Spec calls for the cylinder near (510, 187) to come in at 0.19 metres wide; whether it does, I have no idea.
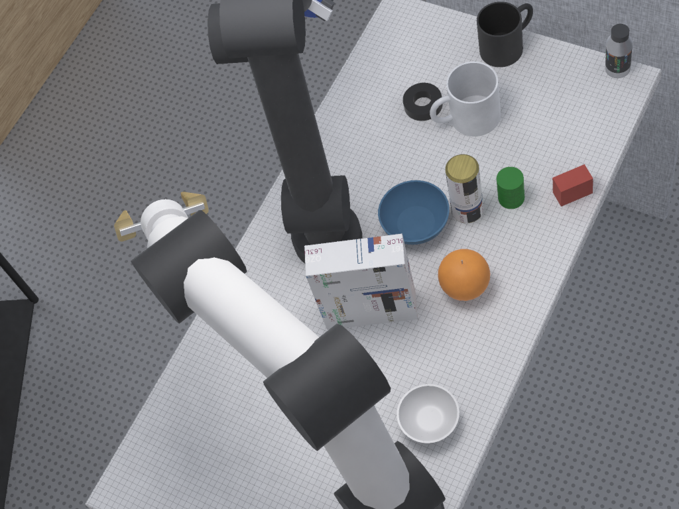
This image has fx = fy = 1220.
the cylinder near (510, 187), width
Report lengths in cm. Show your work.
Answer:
Depth ≈ 195.9 cm
Edge pixels: (497, 188), (524, 187)
Size in the image = √((524 − 497)² + (188 − 187)²) = 27 px
Physical size = depth × size in the image ÷ focal length = 195.9 × 27 ÷ 1220 = 4.3 cm
